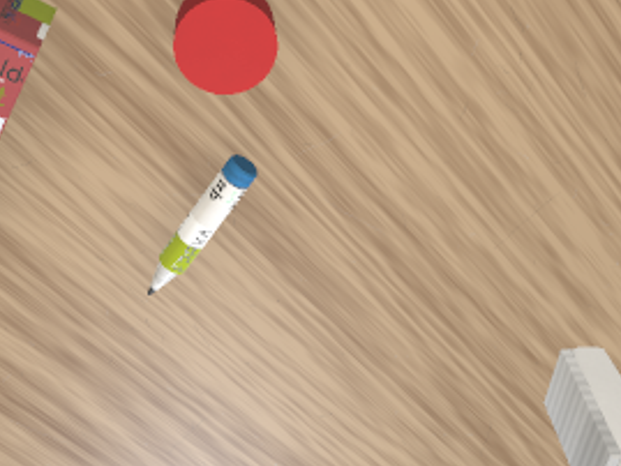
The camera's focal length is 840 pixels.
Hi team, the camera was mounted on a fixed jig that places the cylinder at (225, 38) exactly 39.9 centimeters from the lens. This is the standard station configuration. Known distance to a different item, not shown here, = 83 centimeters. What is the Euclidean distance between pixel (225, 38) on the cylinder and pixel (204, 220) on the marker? About 11.3 centimeters
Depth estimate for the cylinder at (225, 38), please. 39.9 centimeters
